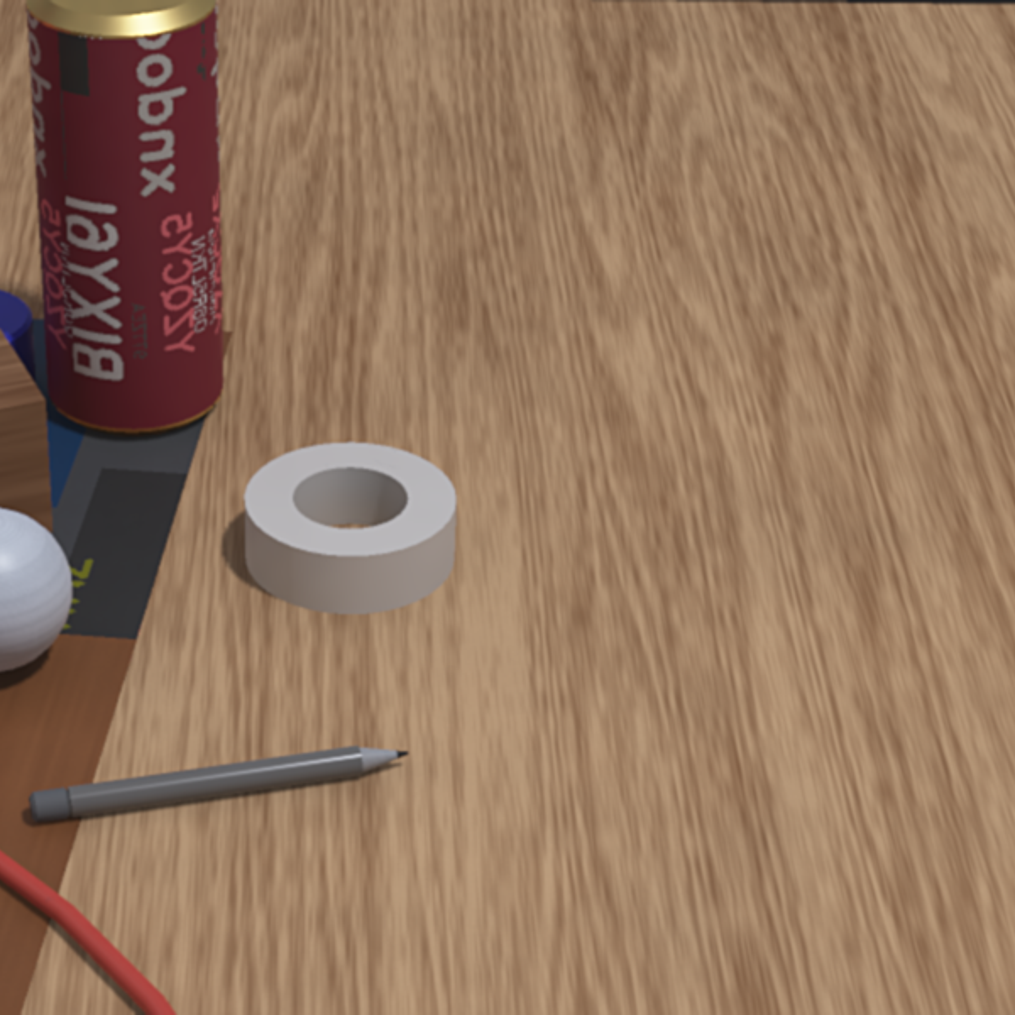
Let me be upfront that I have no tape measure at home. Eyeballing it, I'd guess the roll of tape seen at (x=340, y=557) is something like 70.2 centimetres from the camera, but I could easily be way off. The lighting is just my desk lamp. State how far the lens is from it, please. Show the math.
Actual span ≈ 5.7 cm
Edges: (246, 528), (454, 528)
Span in the image = 454 − 246 = 208 px
Focal length ≈ 2890 px
Distance = focal length × actual span / span in the image = 2890 × 5.7 / 208 = 79.2 cm
